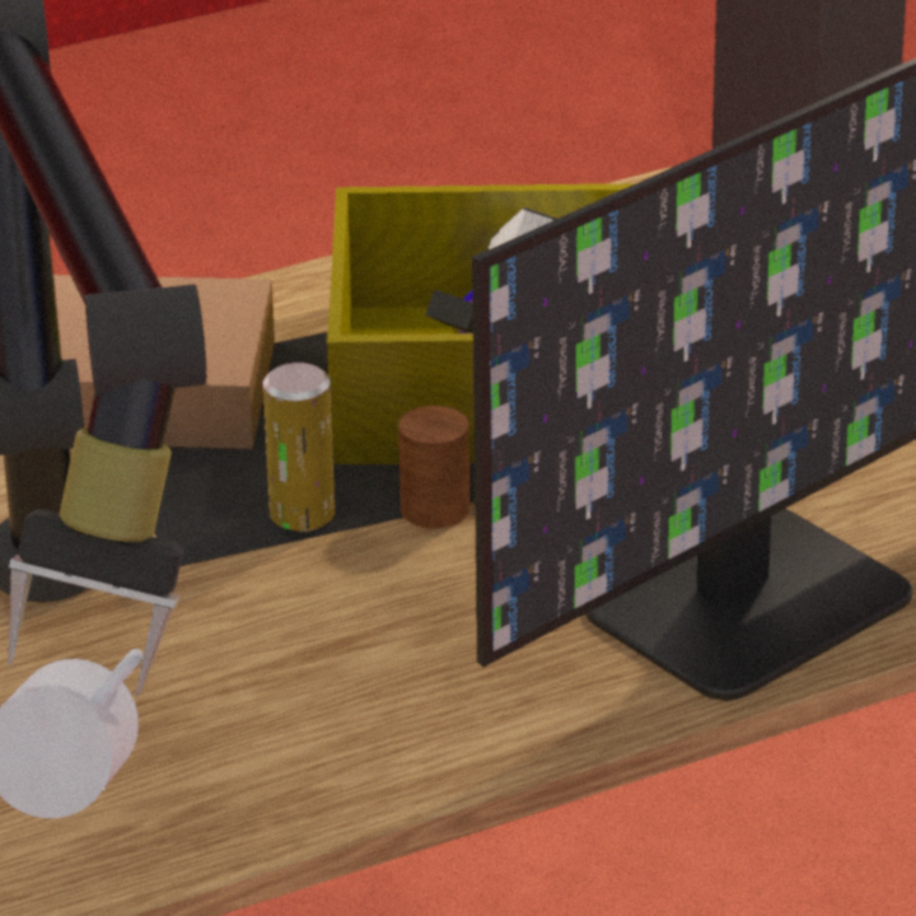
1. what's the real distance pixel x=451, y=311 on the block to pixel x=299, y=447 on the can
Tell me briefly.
0.22 meters
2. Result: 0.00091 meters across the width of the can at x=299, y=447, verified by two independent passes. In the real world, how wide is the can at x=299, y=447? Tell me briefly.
I think there's been a mix-up: it looks like 0.05 meters, not 0.00091 meters.
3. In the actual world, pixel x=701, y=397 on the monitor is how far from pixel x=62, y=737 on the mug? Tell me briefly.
About 0.56 meters.
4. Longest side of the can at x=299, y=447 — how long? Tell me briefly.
0.14 meters.
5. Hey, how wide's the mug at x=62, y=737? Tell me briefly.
Maybe 0.12 meters.
